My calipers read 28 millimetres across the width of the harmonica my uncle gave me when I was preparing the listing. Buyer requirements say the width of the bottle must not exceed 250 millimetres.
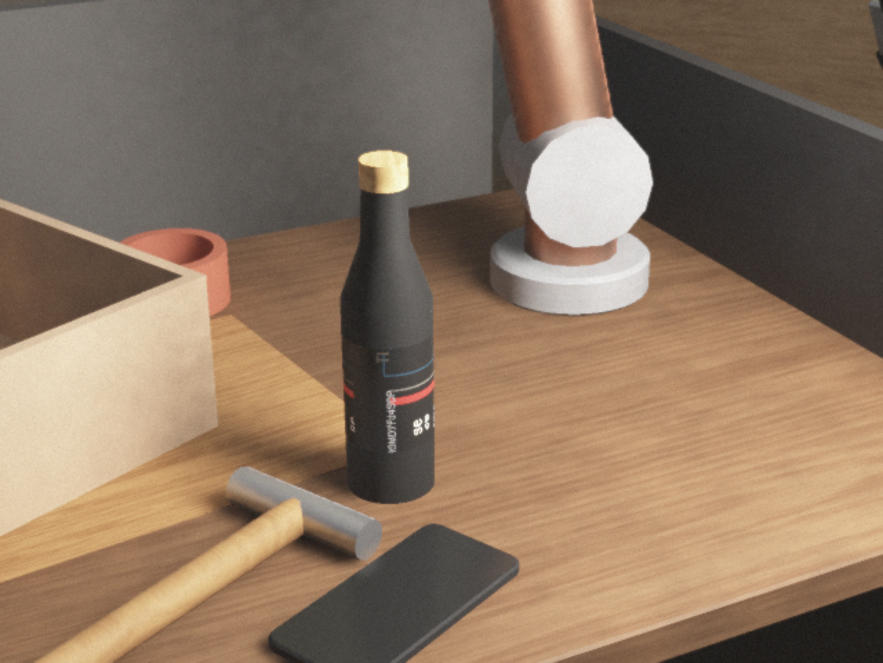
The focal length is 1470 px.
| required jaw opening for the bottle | 58 millimetres. |
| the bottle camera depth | 932 millimetres. |
